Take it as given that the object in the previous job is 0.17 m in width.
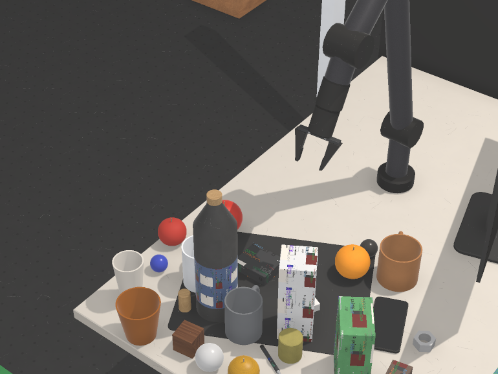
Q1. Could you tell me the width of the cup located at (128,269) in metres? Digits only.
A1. 0.06

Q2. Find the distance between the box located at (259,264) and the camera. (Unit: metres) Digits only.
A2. 2.19

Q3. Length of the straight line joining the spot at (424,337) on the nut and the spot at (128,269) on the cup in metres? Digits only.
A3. 0.63

